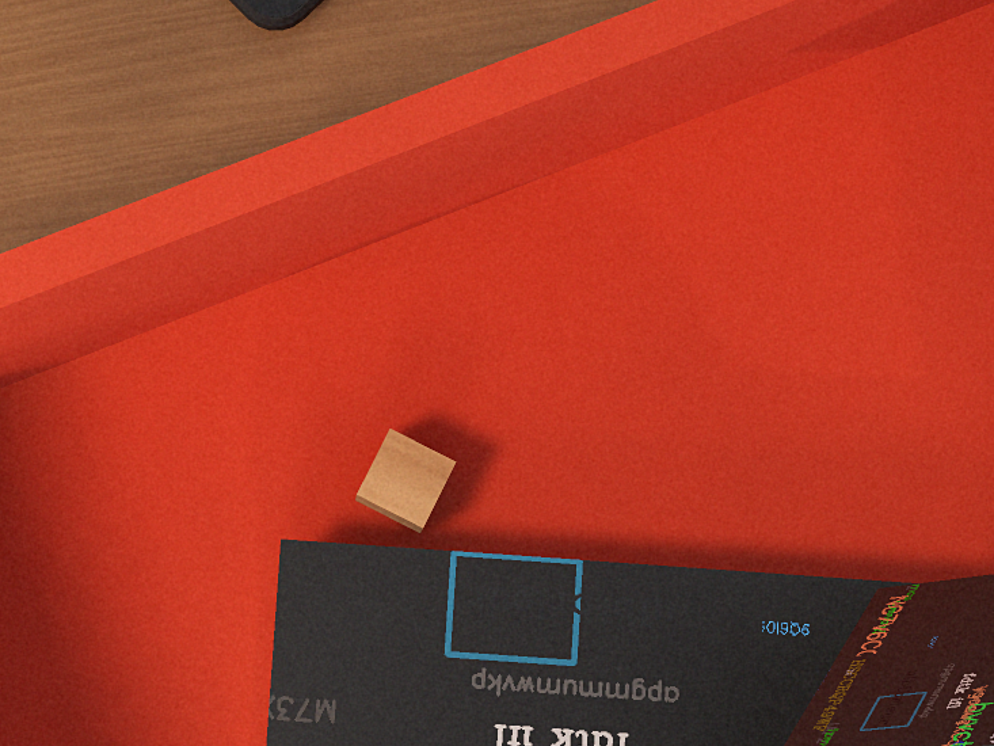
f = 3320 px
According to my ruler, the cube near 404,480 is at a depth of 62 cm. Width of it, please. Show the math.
Distance from the camera ~ 62.0 cm, as given
Edge pixels: (372, 464), (437, 497)
Size in pixels = sqrt((437 - 372)**2 + (497 - 464)**2) = 73 px
Physical size = distance from the camera * size in pixels / focal length = 62.0 * 73 / 3320 = 1.4 cm
